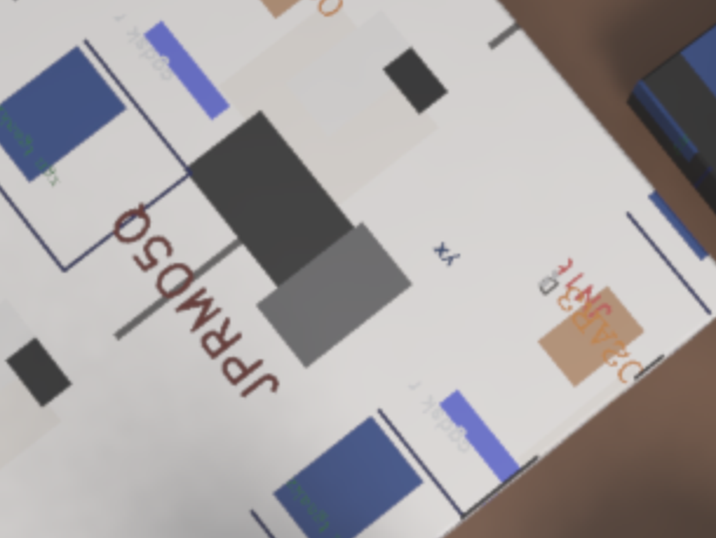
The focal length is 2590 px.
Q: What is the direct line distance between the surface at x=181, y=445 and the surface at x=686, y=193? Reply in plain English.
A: Around 16.6 centimetres, point to point.
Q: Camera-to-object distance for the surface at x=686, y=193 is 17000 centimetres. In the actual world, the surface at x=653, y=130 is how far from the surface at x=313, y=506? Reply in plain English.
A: I'd say 15.4 centimetres.
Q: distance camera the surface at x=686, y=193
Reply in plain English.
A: It looks closer to 67 centimetres, so I'd double-check that 17000 centimetres.
